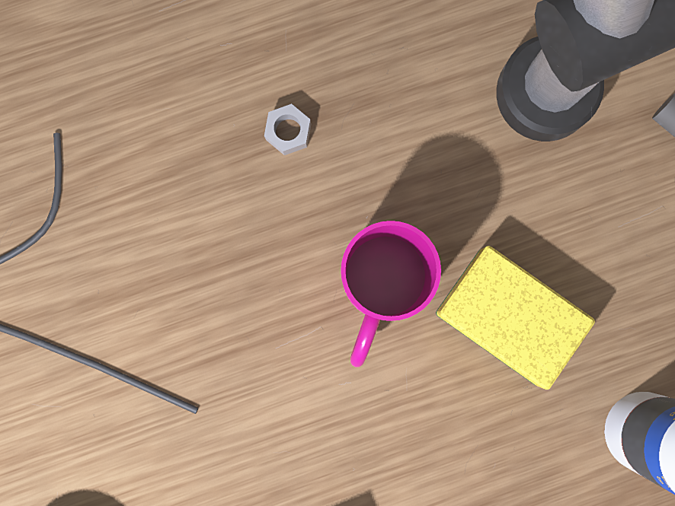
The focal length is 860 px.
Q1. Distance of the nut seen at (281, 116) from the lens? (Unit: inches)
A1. 25.6

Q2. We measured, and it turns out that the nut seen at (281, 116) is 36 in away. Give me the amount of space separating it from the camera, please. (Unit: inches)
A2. 36

